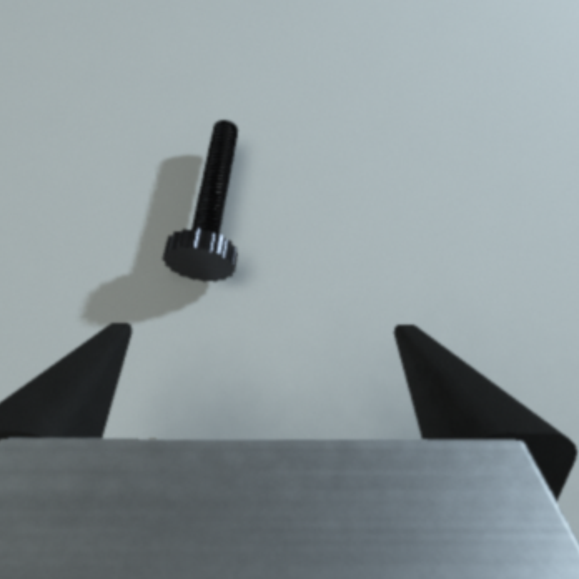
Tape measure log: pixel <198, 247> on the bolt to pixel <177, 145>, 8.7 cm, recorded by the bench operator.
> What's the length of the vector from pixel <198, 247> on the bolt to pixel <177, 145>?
8.7 cm, going by the figure you gave.
